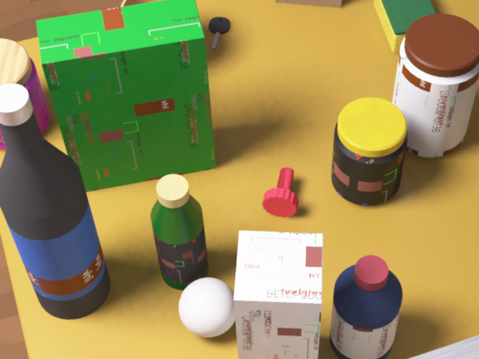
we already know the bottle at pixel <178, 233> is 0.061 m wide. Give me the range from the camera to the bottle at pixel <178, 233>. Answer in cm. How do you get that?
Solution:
Physical size = 6.1 cm (your figure)
Endpoints: (153, 236), (204, 227)
Apparent size = √((204 - 153)² + (236 - 227)²) = 52 px
Focal length ≈ 980 px
Depth = focal length · physical size / apparent size = 980 · 6.1 / 52 = 115.0 cm
